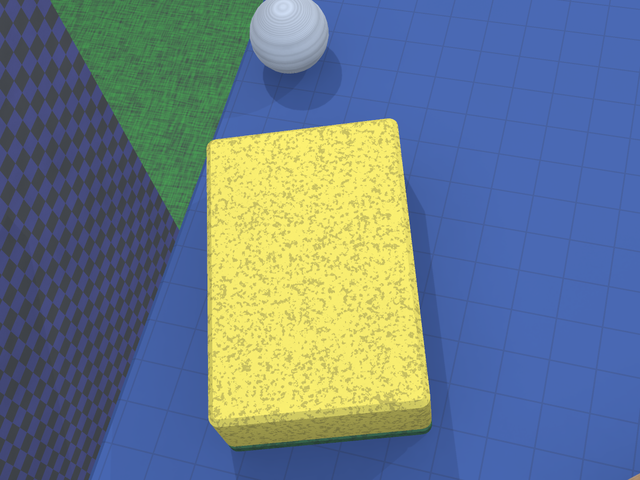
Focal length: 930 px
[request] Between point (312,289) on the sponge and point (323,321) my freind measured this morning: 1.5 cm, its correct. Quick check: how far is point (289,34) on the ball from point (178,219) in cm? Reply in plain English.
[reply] Straight line: 88.8 centimeters.
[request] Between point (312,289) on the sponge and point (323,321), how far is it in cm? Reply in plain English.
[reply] It comes to 1.5 centimeters.
